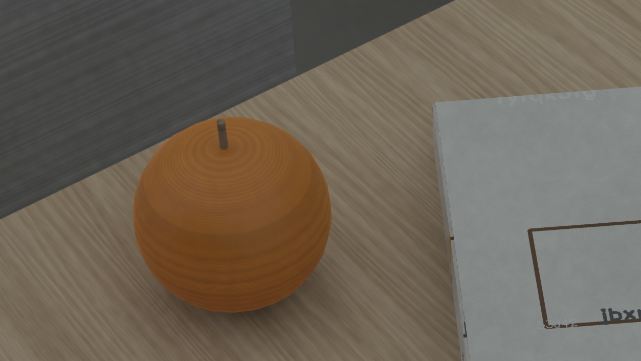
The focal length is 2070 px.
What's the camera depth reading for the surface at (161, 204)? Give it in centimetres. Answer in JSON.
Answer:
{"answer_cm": 61.5}
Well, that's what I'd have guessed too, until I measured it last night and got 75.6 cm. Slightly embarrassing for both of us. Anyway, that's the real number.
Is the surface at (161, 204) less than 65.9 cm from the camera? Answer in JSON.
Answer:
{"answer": false}
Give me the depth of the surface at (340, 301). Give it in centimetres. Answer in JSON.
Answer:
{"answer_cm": 79.5}
